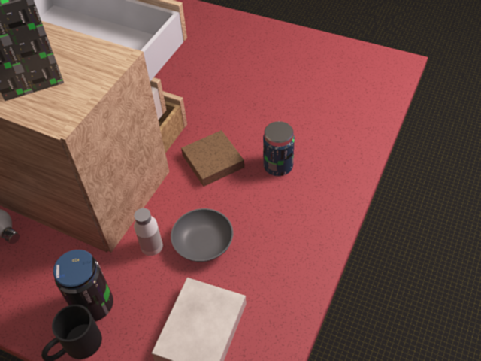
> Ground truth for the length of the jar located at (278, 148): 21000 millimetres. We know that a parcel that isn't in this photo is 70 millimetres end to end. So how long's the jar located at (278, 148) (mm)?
I think there's been a mix-up: it looks like 119 millimetres, not 21000 millimetres.
